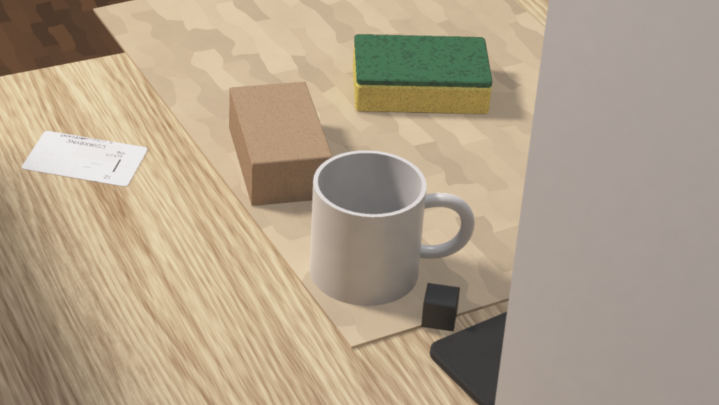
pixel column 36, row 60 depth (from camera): 2636 millimeters.
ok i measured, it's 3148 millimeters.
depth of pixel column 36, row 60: 3148 millimeters.
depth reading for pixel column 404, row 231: 1414 millimeters.
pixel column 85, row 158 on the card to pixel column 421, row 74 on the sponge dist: 333 millimeters.
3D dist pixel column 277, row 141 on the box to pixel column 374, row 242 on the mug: 190 millimeters.
